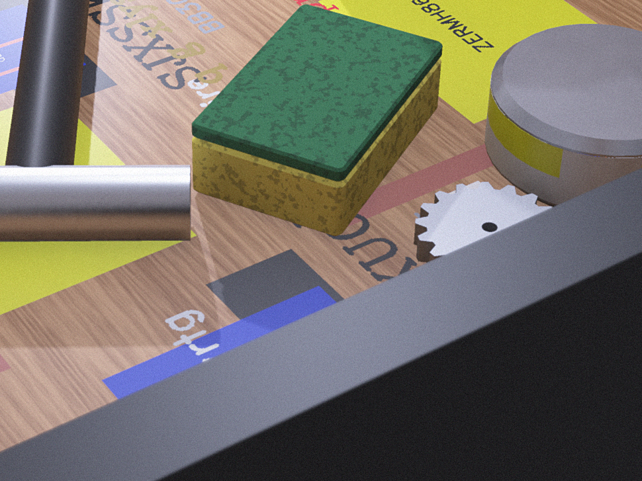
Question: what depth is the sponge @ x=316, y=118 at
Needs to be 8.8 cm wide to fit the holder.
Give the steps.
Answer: Physical size ≈ 6.7 cm
Edges: (247, 63), (389, 171)
Apparent size = sqrt((389 - 247)^2 + (171 - 63)^2) = 178 px
Focal length ≈ 1840 px
Depth = focal length * physical size / apparent size = 1840 * 6.7 / 178 = 69.3 cm
